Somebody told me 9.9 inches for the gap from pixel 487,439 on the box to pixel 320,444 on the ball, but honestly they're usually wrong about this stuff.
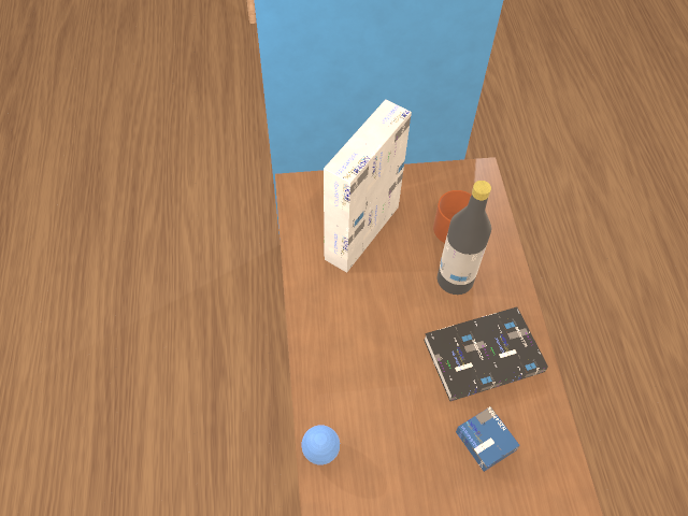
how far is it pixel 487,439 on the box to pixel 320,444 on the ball around 11.6 inches
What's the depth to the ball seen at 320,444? around 46.4 inches
